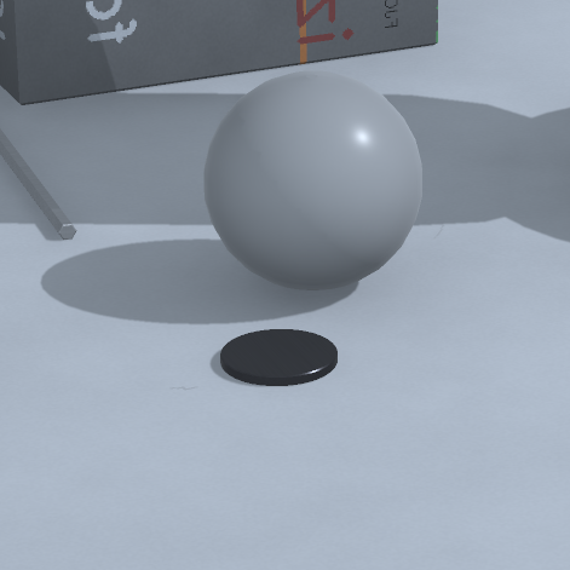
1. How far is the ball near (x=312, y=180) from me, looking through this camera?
51.6 cm
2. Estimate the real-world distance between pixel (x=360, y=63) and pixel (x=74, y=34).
7.3 cm
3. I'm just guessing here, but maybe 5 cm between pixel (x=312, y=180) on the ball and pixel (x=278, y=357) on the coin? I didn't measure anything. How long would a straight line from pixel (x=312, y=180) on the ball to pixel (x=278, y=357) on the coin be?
3.4 cm
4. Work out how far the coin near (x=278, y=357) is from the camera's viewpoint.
50.8 cm
